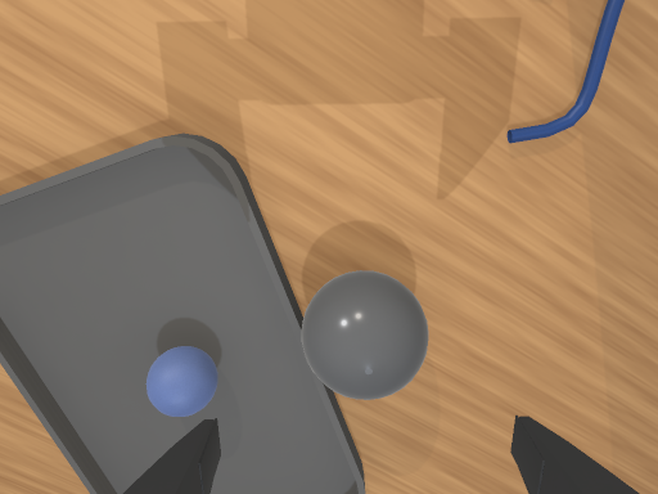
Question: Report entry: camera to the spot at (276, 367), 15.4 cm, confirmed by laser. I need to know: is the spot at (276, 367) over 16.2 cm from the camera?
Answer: No.

